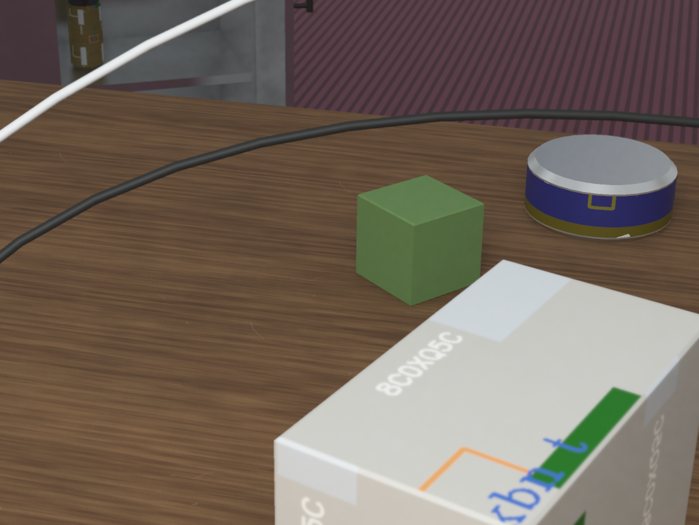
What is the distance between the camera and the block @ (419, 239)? 687 mm
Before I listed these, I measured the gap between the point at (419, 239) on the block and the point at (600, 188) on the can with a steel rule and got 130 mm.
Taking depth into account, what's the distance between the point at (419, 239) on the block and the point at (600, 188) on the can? 130 mm
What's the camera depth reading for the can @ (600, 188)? 769 mm
